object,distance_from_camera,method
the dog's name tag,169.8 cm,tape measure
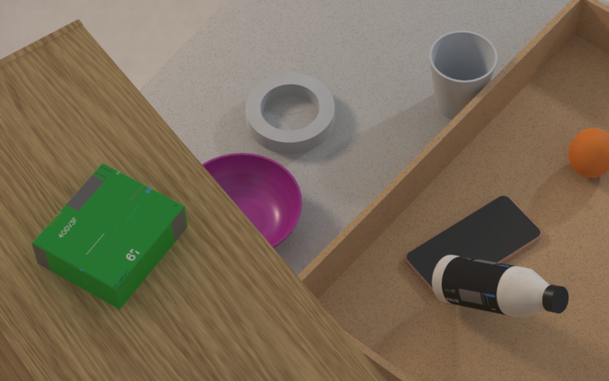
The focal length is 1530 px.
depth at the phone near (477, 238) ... 184 cm
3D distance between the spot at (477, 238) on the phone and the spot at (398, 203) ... 10.4 cm
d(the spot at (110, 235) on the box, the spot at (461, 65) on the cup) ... 99.1 cm
